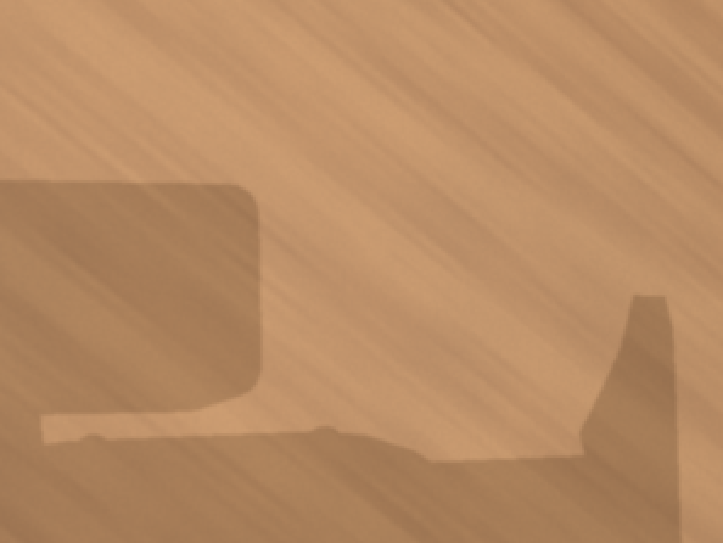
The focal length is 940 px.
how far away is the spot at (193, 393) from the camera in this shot 14.3 cm from the camera.
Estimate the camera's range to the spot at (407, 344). I'd say 14.9 cm.
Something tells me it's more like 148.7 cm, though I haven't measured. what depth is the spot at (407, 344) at 14.9 cm.
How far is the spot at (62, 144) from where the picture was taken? Depth: 14 cm.
